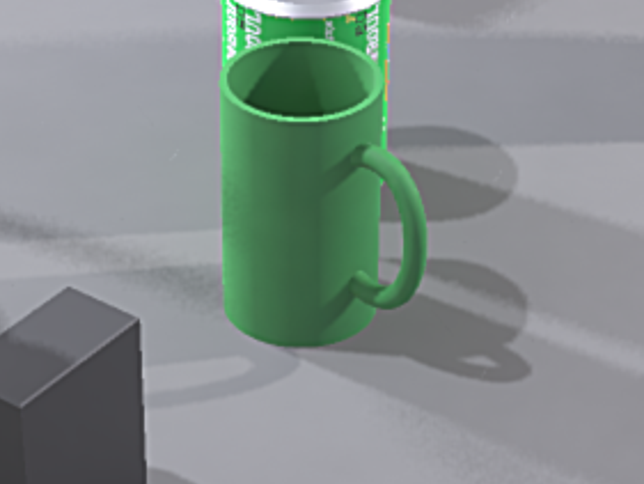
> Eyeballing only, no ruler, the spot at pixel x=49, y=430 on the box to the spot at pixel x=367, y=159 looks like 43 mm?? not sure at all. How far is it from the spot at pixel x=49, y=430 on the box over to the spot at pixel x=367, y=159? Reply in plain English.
Straight-line distance, the spot at pixel x=49, y=430 on the box to the spot at pixel x=367, y=159: 178 mm.
